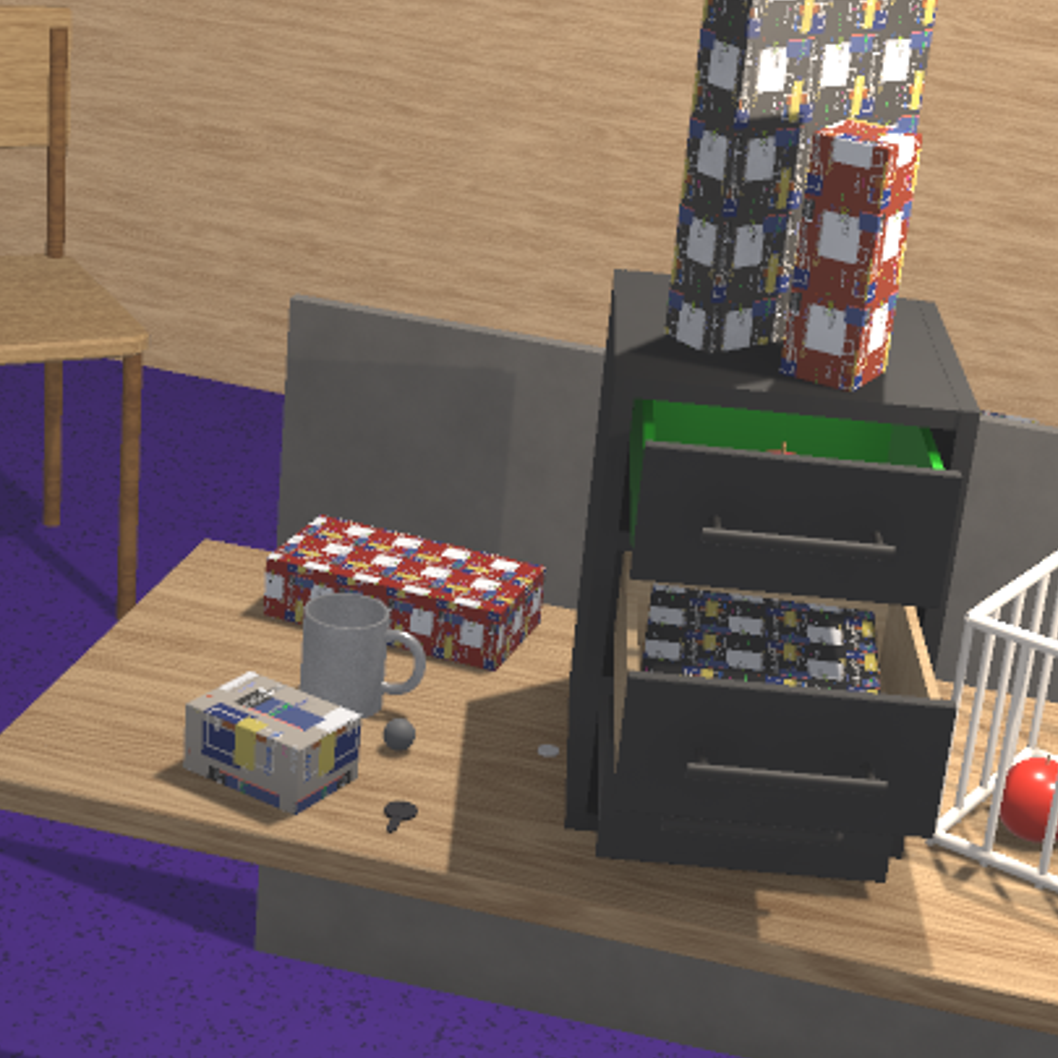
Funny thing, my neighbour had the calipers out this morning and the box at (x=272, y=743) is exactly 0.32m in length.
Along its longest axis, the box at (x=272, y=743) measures 0.32m.
